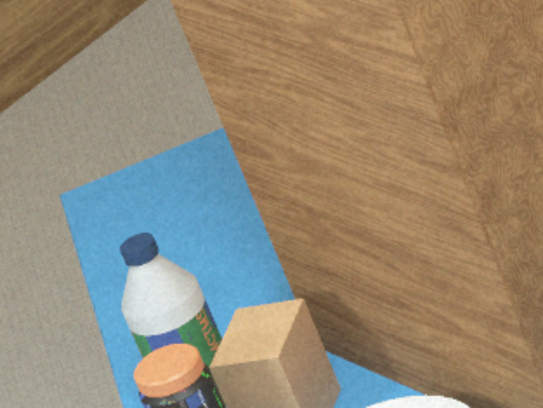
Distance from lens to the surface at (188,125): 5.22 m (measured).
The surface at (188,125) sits 5.22 m from the camera.
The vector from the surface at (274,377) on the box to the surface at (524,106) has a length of 0.33 m.
